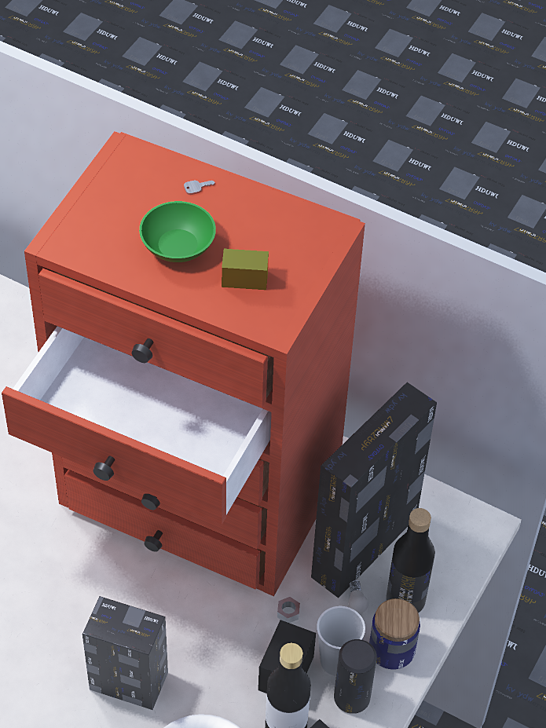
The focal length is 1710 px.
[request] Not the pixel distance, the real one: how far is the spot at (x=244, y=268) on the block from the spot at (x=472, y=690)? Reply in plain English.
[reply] My estimate is 1.5 metres.
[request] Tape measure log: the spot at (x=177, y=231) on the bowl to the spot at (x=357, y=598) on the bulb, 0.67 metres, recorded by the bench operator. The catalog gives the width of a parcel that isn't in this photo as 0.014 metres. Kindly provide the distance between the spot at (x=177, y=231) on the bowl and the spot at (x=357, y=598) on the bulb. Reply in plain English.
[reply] I get 0.67 metres.
